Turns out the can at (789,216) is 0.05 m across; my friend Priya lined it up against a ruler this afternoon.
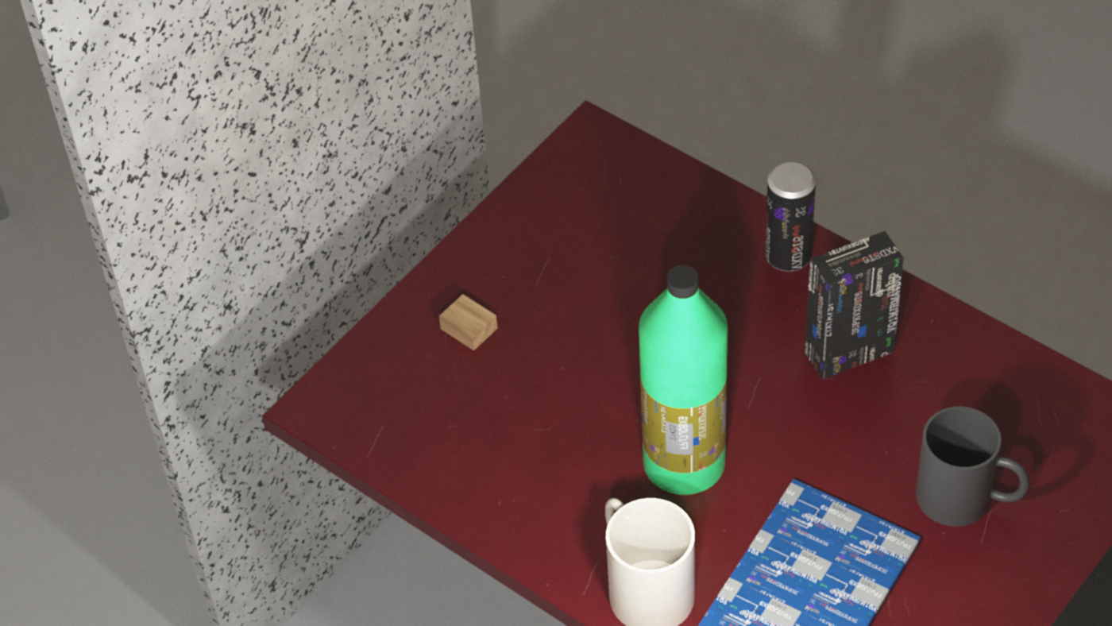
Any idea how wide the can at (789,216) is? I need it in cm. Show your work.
Actual span ≈ 5.0 cm (given)
There's nothing to calculate: the width is 5.0 cm.
